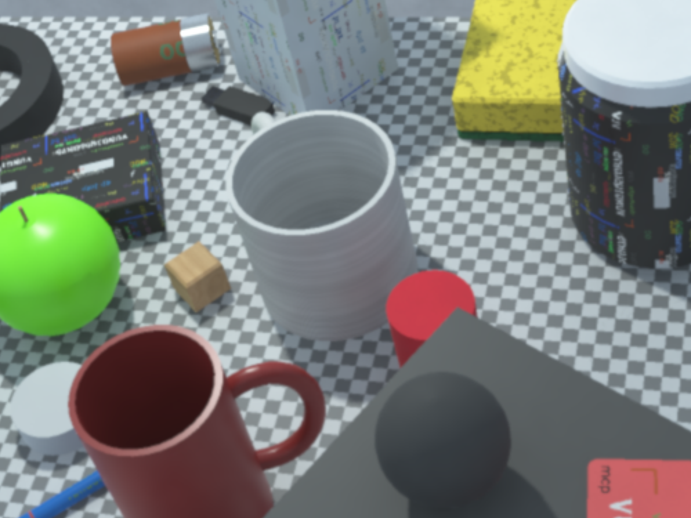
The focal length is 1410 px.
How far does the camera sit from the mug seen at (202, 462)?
57.4 cm
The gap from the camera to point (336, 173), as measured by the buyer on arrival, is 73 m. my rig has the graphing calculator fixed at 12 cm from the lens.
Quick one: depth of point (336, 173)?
Roughly 72.8 cm. The 73 m figure must have the wrong number or unit.
